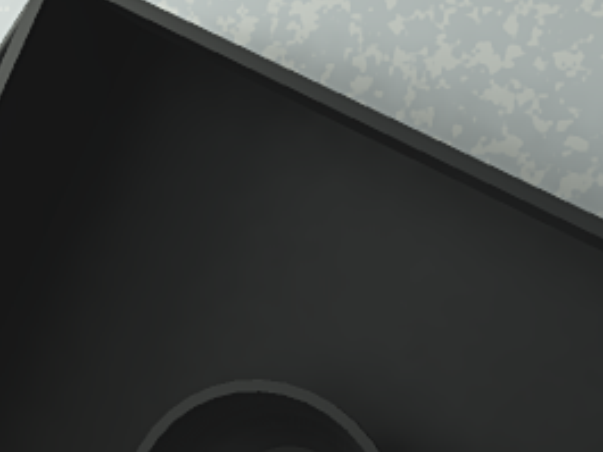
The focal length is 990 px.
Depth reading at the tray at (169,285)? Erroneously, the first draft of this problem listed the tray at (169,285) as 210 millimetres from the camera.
approximately 301 millimetres
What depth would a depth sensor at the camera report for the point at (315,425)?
approximately 268 millimetres
